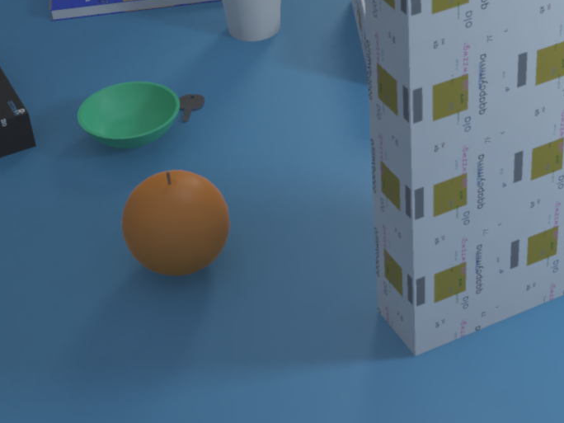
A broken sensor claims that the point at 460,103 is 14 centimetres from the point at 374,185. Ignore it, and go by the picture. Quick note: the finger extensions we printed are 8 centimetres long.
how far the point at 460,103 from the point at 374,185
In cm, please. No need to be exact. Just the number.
10
